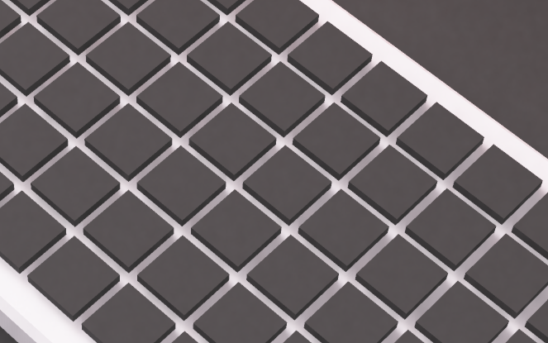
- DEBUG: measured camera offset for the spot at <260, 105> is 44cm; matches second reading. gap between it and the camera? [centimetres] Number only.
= 44
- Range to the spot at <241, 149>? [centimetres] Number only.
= 43.2
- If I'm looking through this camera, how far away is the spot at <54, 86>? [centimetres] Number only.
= 43.9
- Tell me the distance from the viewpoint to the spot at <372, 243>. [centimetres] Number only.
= 42
